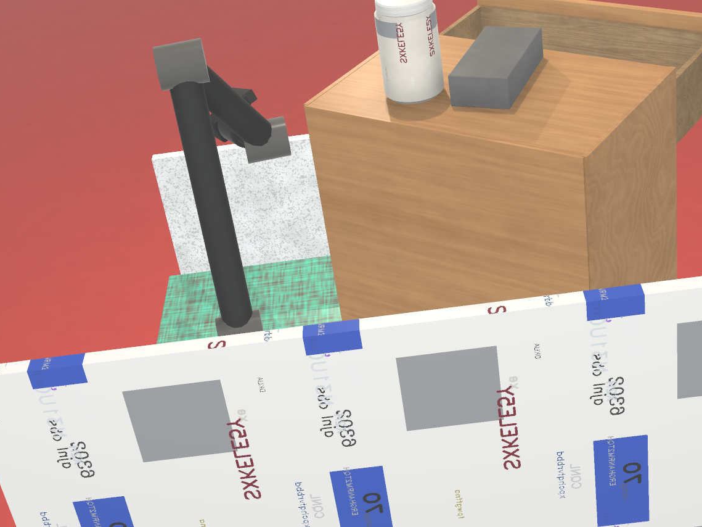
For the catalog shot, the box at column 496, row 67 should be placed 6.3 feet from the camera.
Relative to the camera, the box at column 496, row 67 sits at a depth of 5.3 feet.
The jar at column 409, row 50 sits 5.3 feet from the camera.
